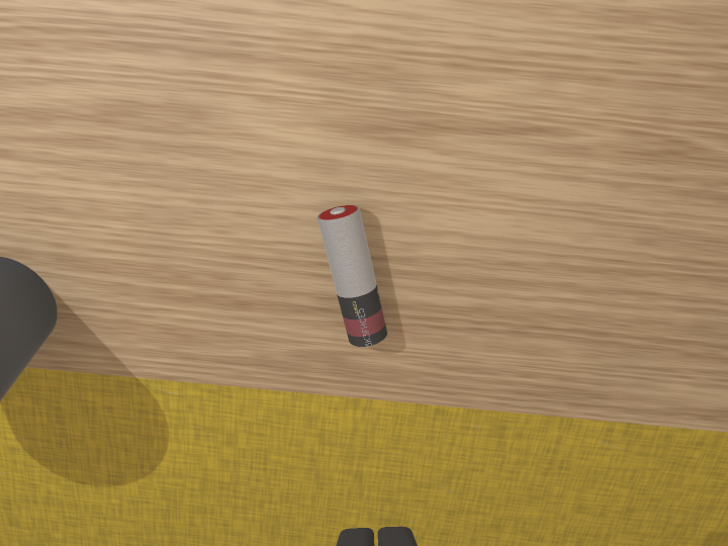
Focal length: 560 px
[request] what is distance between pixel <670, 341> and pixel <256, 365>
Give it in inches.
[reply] 9
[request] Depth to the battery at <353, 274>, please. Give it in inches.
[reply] 10.6
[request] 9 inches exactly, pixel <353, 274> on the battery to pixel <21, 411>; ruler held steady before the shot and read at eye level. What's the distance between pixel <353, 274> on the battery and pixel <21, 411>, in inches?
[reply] 9
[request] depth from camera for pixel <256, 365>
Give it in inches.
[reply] 12.5
